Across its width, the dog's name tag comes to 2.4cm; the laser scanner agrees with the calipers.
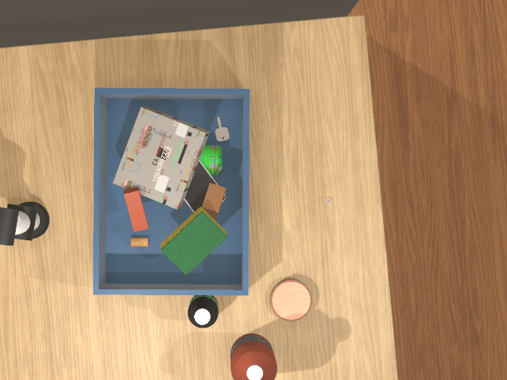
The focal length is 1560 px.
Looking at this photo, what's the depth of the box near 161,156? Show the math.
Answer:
Real size ≈ 14.5 cm
Opposite edges: (126, 144), (195, 170)
Size in pixels = sqrt((195 - 126)^2 + (170 - 144)^2) = 74 px
Depth = focal length * real size / size in pixels = 1560 * 14.5 / 74 = 305.7 cm
